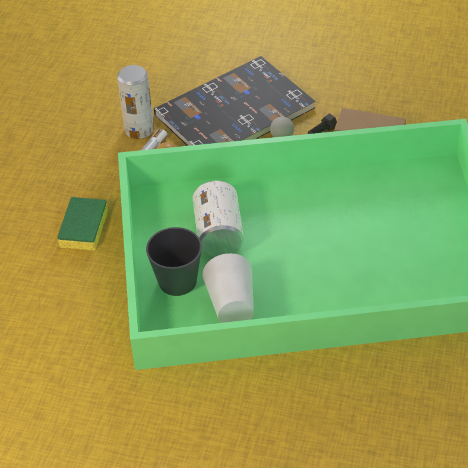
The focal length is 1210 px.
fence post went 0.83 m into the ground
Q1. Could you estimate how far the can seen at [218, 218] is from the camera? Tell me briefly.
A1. About 1.94 m.

